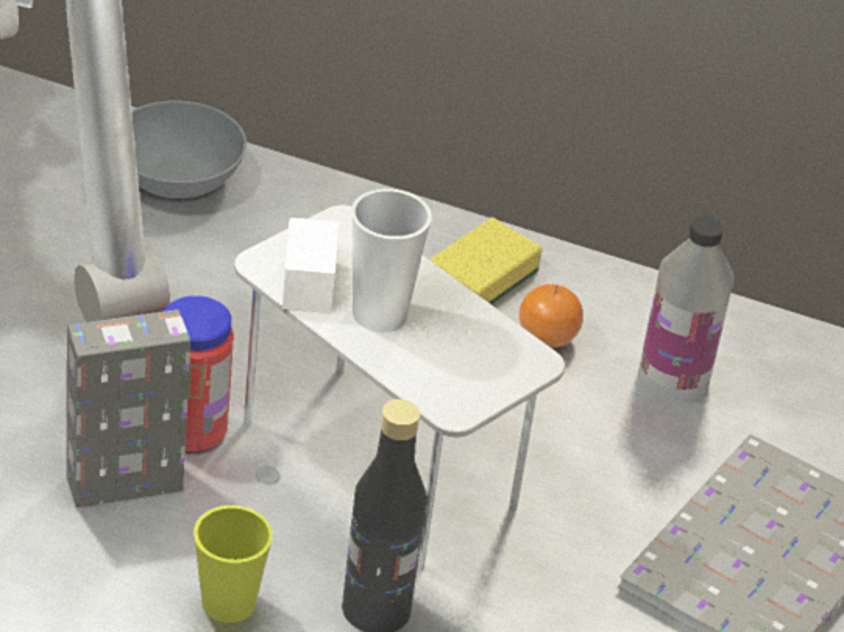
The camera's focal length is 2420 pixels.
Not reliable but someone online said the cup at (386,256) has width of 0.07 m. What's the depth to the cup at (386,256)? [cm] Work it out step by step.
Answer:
Physical size ≈ 5.6 cm
Edge pixels: (353, 260), (420, 260)
Size in pixels = 420 − 353 = 67 px
Depth = focal length × physical size ÷ size in pixels = 2420 × 5.6 ÷ 67 = 202.3 cm
